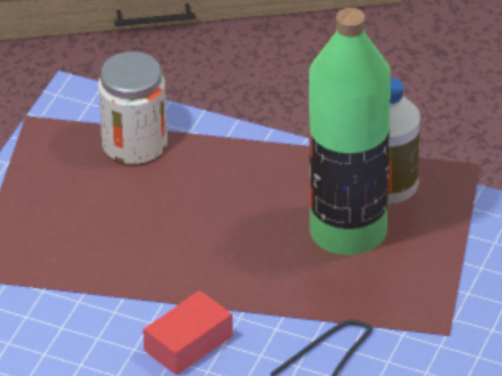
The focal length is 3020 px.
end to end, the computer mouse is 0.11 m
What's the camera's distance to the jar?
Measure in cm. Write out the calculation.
Actual size: about 13.1 cm
Opposite edges: (130, 51), (135, 163)
Size in the image = sqrt((135 - 130)^2 + (163 - 51)^2) = 112 px
Depth = focal length * actual size / size in the image = 3020 * 13.1 / 112 = 353.2 cm
